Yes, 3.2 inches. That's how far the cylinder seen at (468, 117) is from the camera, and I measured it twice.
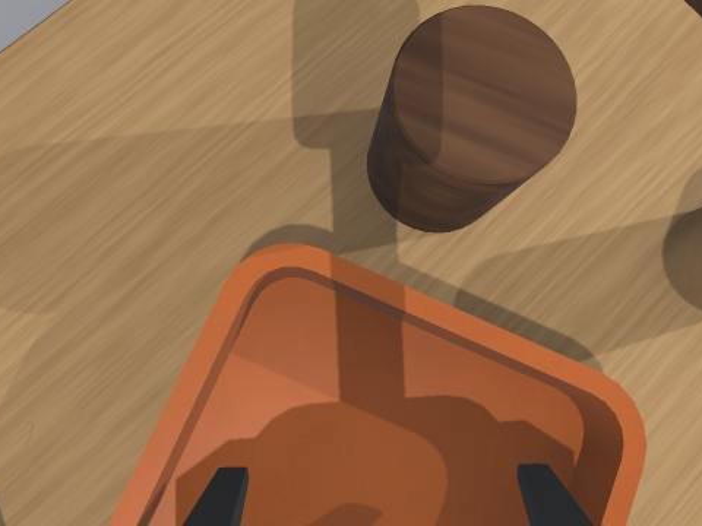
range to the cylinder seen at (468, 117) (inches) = 3.2
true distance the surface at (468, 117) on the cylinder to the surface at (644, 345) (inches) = 2.6
